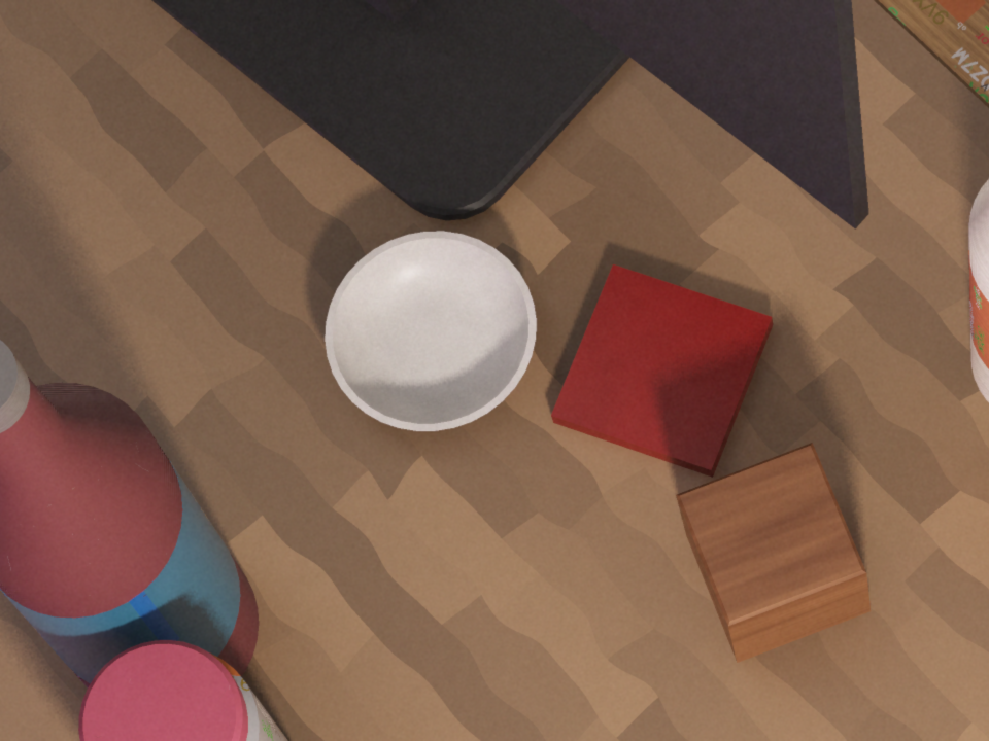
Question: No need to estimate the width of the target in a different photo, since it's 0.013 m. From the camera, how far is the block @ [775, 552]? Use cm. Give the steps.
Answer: Real size ≈ 5.7 cm
Opposite edges: (704, 579), (846, 524)
Size in the image = √((846 − 704)² + (579 − 524)²) = 152 px
Focal length ≈ 3790 px
Distance = focal length × real size / size in the image = 3790 × 5.7 / 152 = 142.1 cm
